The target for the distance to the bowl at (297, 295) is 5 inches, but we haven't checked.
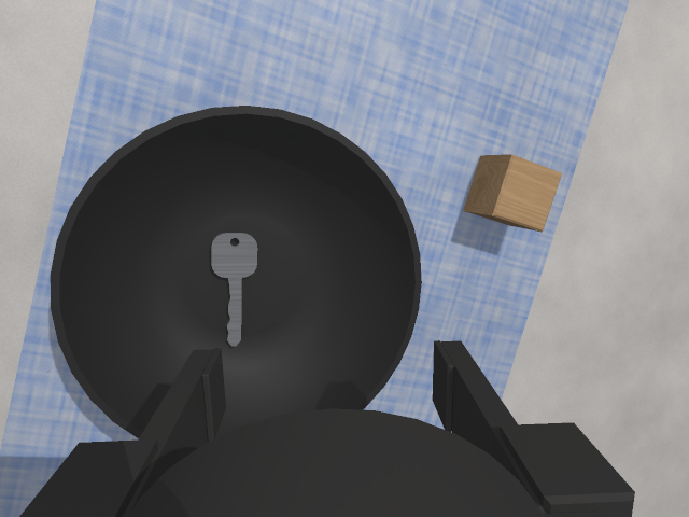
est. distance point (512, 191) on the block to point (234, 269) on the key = 5 inches.
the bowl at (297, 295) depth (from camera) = 9 inches.
